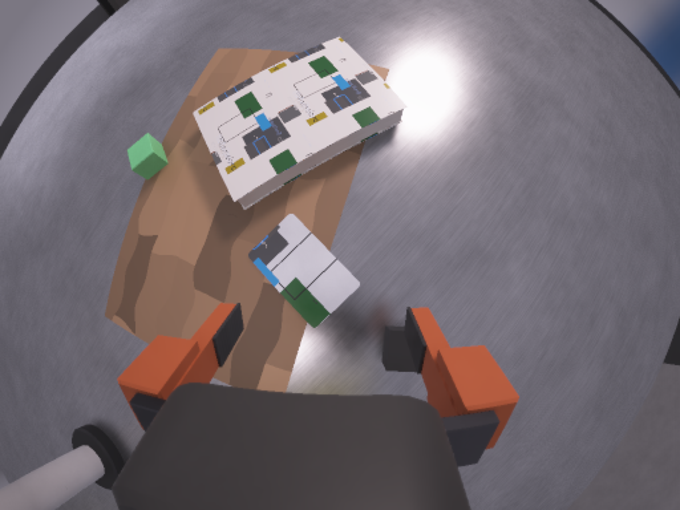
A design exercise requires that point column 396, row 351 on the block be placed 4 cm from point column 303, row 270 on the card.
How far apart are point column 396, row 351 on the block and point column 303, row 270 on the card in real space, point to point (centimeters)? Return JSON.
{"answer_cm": 9.9}
